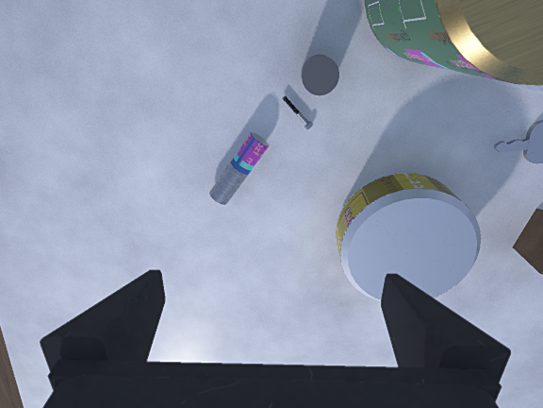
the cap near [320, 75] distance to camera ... 7.8 in.
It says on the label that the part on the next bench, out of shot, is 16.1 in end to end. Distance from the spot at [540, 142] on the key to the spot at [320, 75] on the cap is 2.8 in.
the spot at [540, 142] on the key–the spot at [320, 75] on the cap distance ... 2.8 in.
